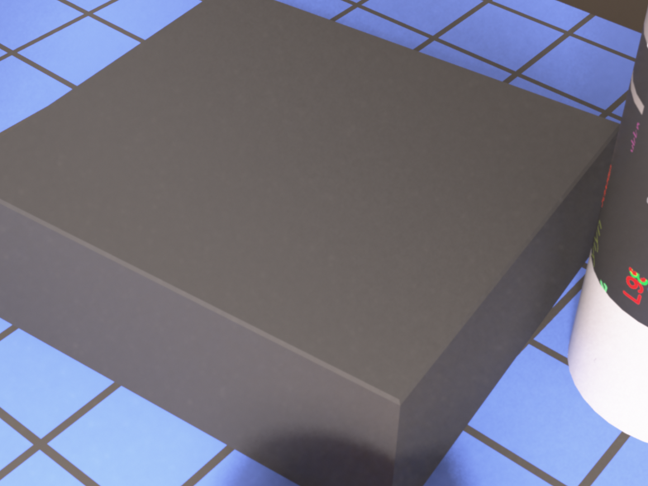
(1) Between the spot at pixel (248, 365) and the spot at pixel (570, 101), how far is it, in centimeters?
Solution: 20.7 centimeters
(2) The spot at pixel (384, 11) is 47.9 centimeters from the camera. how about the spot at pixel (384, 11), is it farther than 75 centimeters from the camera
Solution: no
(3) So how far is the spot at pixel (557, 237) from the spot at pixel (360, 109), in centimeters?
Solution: 6.8 centimeters
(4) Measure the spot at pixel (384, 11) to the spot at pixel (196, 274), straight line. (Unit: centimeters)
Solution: 22.9 centimeters
